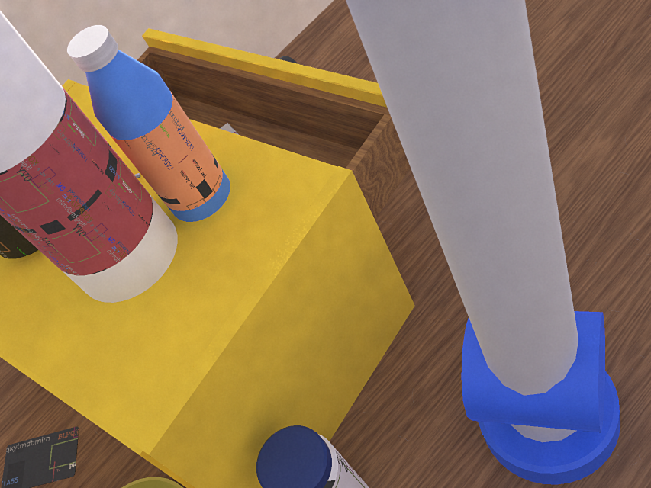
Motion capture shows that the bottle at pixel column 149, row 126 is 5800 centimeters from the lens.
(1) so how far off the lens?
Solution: About 54 centimeters, going by the photo. Is 5800 centimeters a typo?
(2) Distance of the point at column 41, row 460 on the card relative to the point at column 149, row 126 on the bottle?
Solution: around 43.2 centimeters
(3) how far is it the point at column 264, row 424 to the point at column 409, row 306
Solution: around 20.5 centimeters
